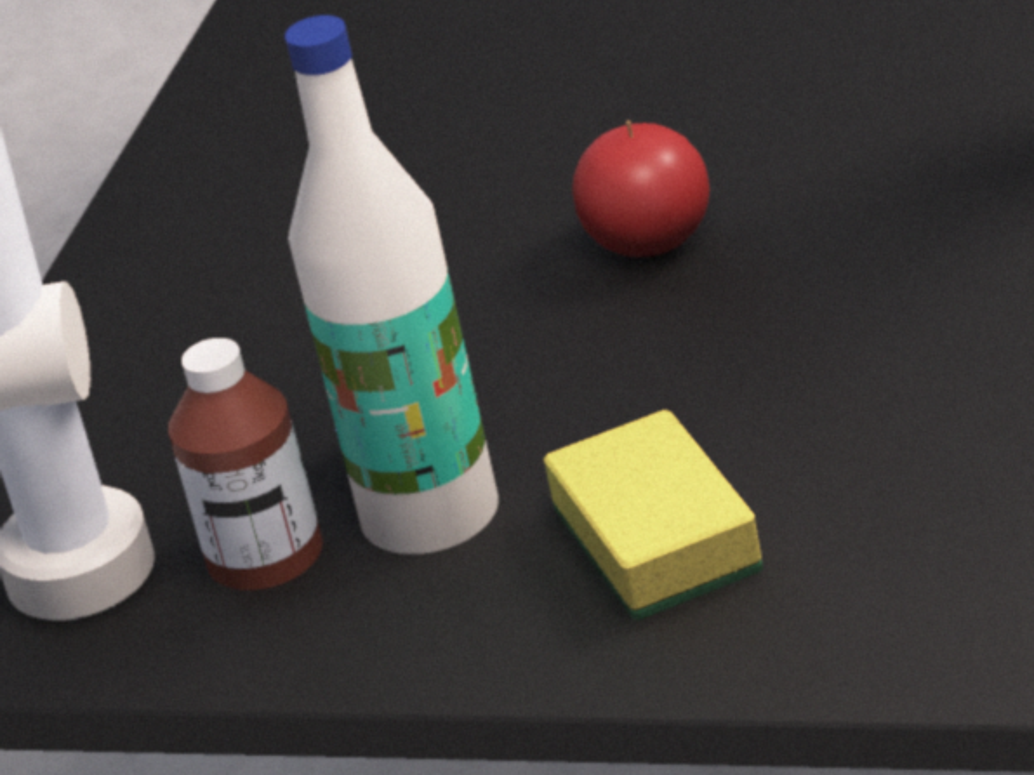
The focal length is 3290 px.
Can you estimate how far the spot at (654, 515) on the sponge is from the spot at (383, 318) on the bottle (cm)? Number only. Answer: 17
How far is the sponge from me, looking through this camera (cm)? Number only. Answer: 170
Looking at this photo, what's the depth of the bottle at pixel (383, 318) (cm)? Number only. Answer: 168
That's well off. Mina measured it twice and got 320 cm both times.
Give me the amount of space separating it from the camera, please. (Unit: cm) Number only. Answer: 320
